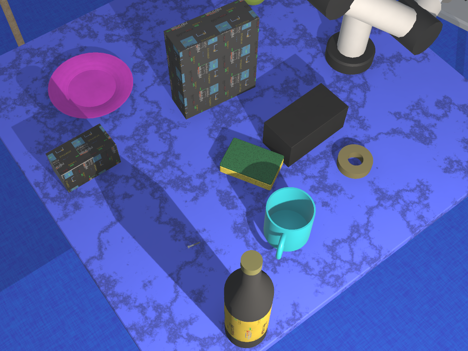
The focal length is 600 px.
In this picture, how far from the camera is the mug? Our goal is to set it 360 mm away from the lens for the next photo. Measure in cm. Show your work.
Physical span ≈ 8.7 cm
Edges: (264, 220), (311, 226)
Span in the image = √((311 − 264)² + (226 − 220)²) = 47 px
Depth = focal length × physical span / span in the image = 600 × 8.7 / 47 = 111.1 cm
